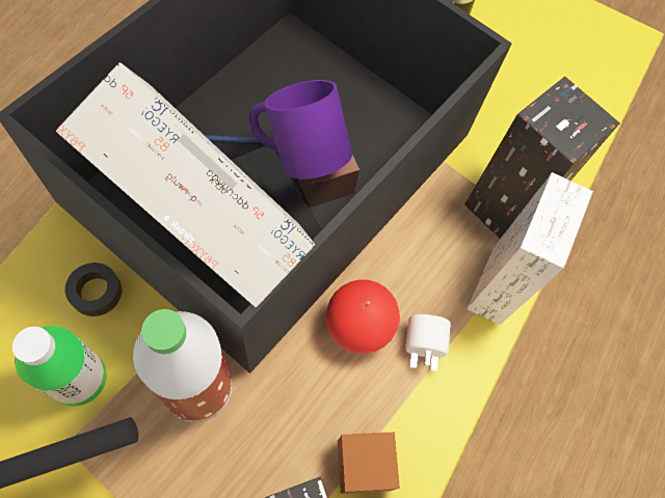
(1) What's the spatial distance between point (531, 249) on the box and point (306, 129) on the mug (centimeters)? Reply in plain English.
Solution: I'd say 24 cm.
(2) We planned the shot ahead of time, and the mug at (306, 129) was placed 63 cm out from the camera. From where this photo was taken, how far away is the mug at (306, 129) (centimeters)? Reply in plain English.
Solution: 63 cm, going by the figure you gave.
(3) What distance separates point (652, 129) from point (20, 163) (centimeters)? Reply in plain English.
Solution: It comes to 156 cm.
